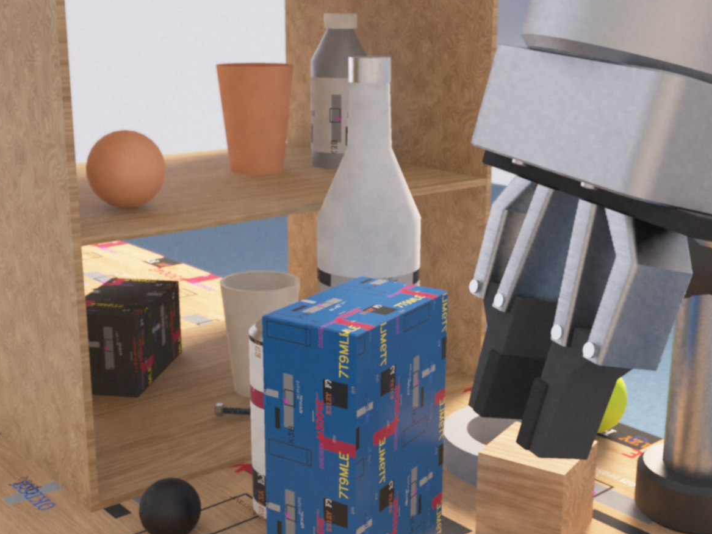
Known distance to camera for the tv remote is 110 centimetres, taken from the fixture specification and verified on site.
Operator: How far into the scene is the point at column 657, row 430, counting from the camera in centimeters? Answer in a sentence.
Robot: The z-distance from the camera to the point at column 657, row 430 is 274 centimetres.
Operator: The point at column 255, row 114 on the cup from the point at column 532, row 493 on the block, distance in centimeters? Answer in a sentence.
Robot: The point at column 255, row 114 on the cup and the point at column 532, row 493 on the block are 41 centimetres apart.
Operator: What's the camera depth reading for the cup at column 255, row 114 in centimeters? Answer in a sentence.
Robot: Along the camera's viewing axis, the cup at column 255, row 114 is 86 centimetres out.
